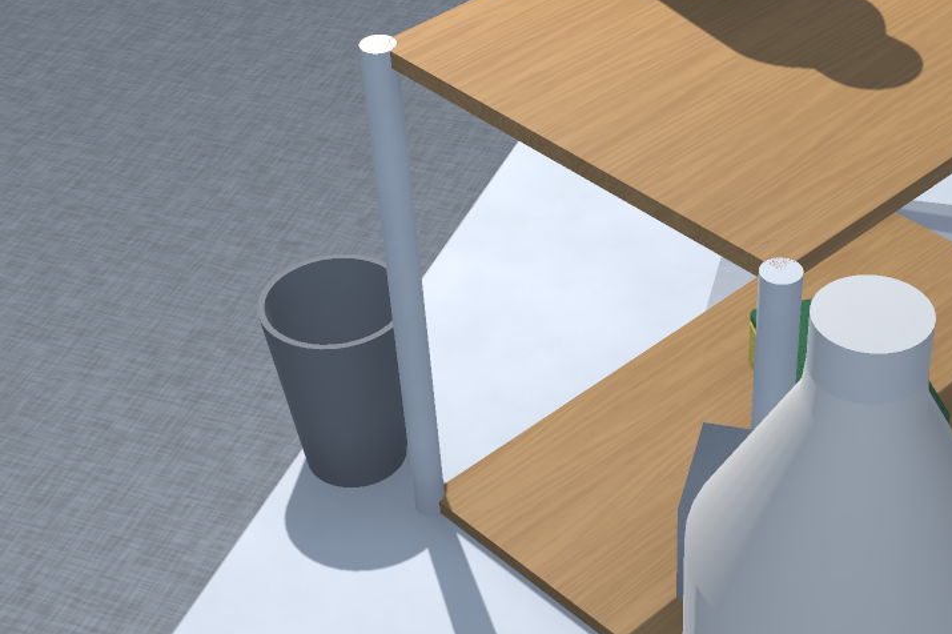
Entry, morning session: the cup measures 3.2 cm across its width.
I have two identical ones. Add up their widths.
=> 6.4 cm.
